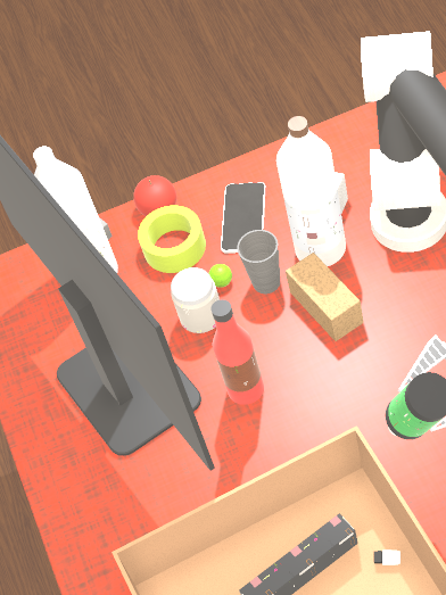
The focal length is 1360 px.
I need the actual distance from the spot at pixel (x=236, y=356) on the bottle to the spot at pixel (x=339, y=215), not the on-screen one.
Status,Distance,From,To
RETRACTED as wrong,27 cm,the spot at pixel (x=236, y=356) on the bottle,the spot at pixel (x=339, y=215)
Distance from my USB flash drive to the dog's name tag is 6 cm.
33 cm
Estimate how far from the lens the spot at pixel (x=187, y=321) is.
225 cm
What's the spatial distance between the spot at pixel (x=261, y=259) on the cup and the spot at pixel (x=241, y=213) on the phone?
13 cm
